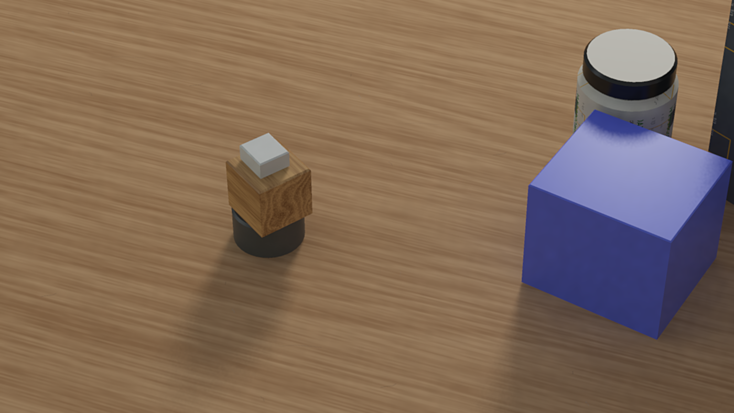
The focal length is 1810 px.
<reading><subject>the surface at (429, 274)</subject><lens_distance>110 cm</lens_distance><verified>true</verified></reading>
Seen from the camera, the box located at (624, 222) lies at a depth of 101.7 cm.
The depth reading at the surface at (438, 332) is 106.4 cm.
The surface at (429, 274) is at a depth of 110 cm.
